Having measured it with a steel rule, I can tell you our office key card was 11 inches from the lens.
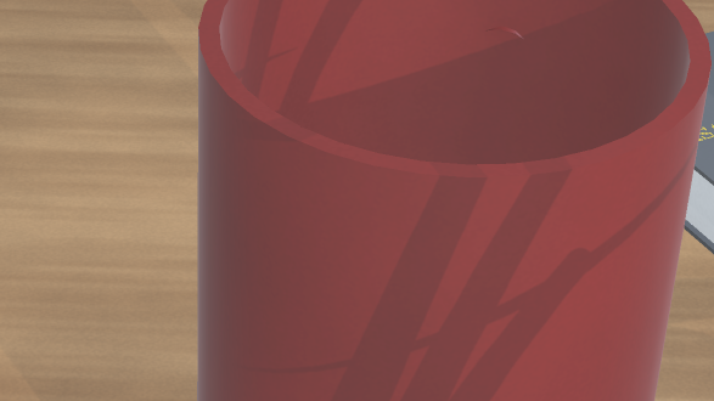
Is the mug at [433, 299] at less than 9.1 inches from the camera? no
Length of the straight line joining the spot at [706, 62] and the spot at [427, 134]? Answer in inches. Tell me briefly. I get 2.6 inches.
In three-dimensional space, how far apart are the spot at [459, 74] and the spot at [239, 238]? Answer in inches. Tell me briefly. About 2.5 inches.
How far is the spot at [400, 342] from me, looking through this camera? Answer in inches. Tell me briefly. 11.2 inches from the camera.
